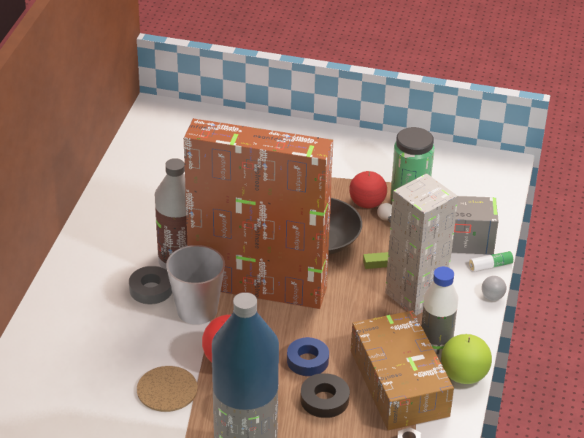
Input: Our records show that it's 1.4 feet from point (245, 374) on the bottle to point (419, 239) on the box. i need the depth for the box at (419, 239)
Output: Roughly 7.1 feet.
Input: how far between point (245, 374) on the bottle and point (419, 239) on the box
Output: 1.4 feet.
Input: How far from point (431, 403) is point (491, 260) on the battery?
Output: Roughly 1.2 feet.
